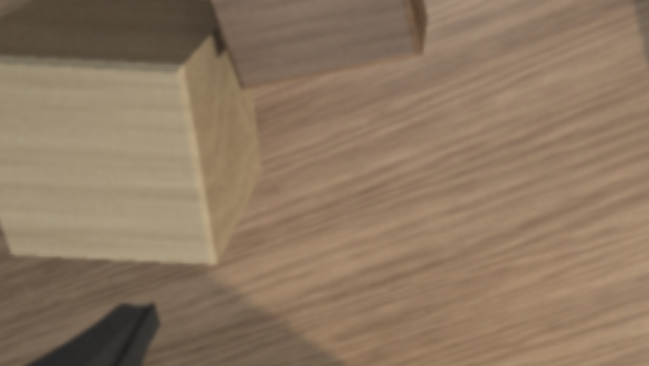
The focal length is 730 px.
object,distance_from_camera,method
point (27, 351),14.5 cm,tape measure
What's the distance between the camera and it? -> 14.5 cm.
